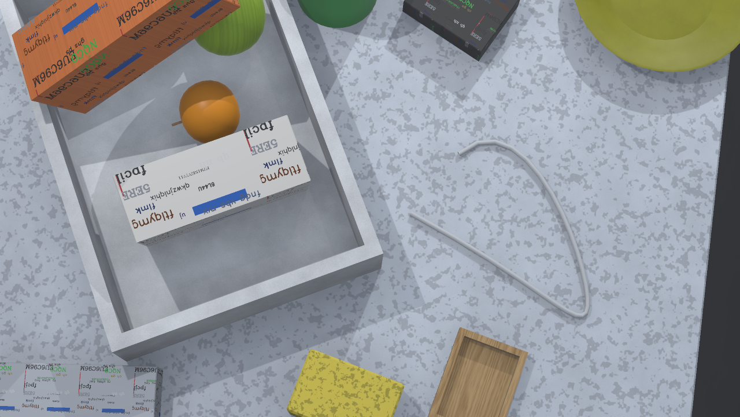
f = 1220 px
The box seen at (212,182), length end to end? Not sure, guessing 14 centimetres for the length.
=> approximately 16.5 centimetres
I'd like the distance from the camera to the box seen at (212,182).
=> approximately 109.8 centimetres
